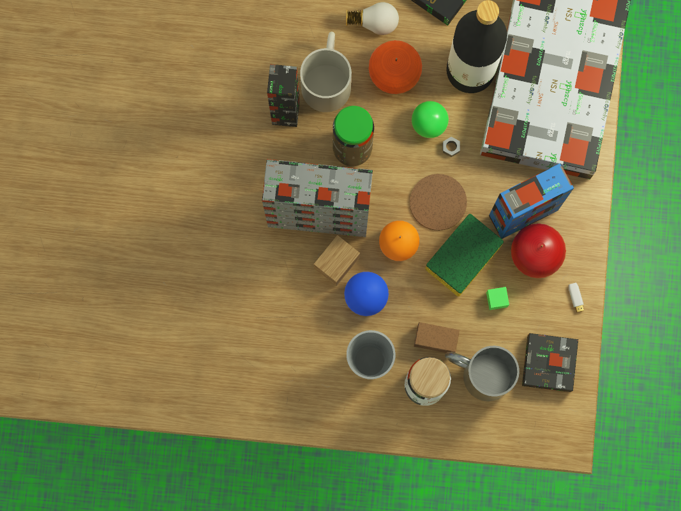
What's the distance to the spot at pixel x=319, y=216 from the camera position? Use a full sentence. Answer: The distance between the lens and the spot at pixel x=319, y=216 is 2.42 m.
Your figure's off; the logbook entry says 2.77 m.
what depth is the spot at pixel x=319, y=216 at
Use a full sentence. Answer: The scene depth at the spot at pixel x=319, y=216 is 2.77 m.
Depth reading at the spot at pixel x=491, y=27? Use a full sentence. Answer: The range from the camera to the spot at pixel x=491, y=27 is 2.67 m.
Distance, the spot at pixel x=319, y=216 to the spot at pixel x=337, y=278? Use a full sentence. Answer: The Euclidean distance from the spot at pixel x=319, y=216 to the spot at pixel x=337, y=278 measures 0.14 m.
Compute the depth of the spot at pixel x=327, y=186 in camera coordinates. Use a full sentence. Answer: The spot at pixel x=327, y=186 has a depth from the camera of 2.69 m.
